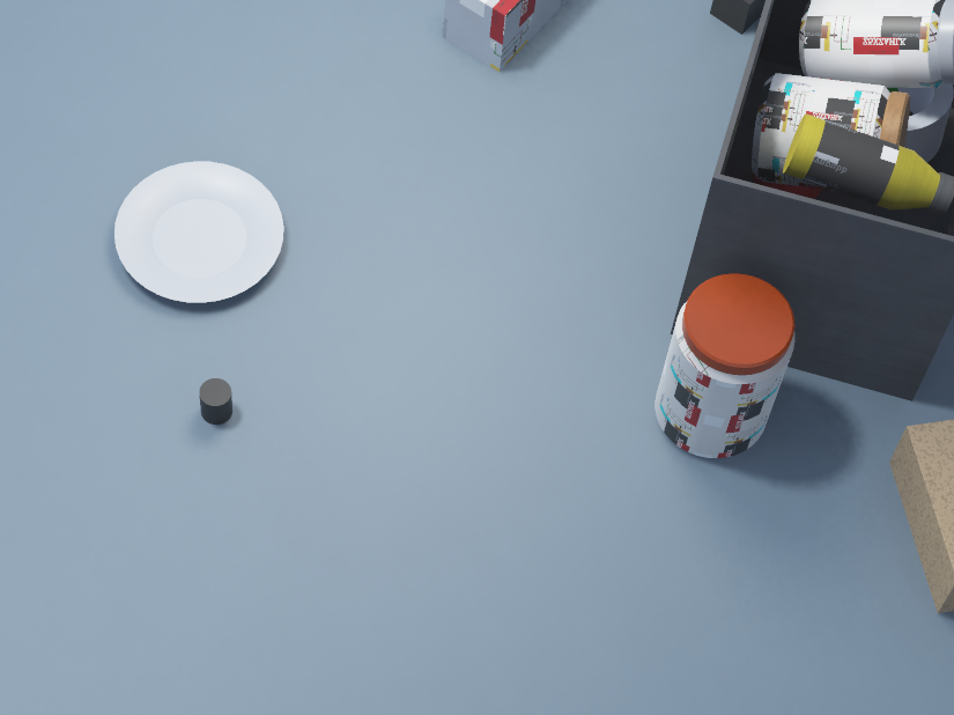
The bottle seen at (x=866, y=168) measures 5cm across.
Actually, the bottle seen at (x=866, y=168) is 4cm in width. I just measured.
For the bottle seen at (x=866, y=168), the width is 4cm.
